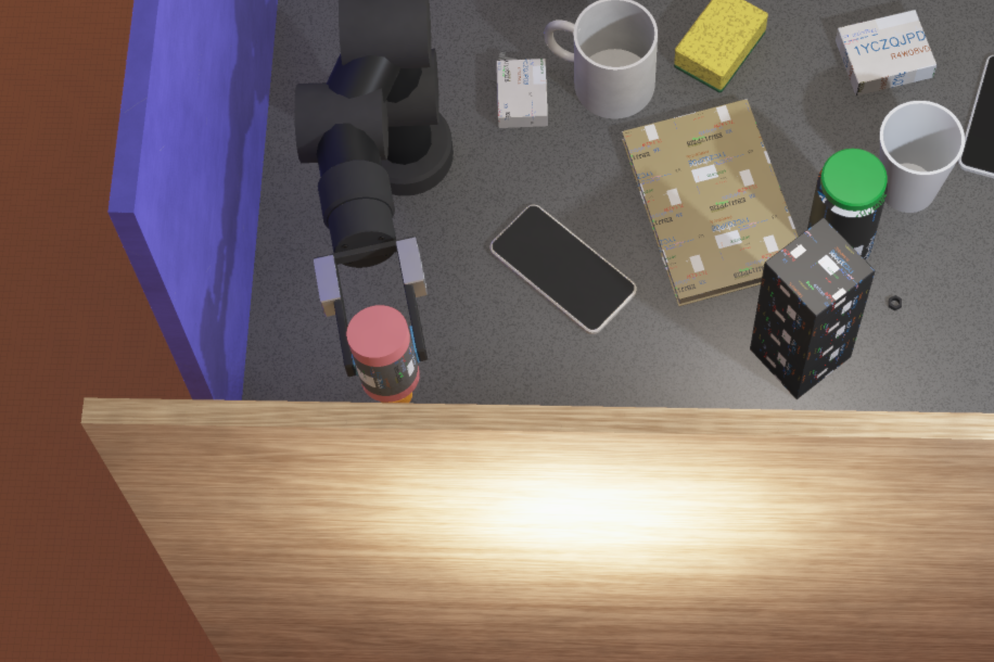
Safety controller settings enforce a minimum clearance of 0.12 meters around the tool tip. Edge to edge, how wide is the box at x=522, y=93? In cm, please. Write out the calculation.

Depth ≈ 228.9 cm
Edges: (497, 94), (546, 92)
Span in pixels = sqrt((546 - 497)^2 + (94 - 92)^2) = 49 px
Focal length ≈ 2180 px
Actual span = depth * span in pixels / focal length = 228.9 * 49 / 2180 = 5.1 cm
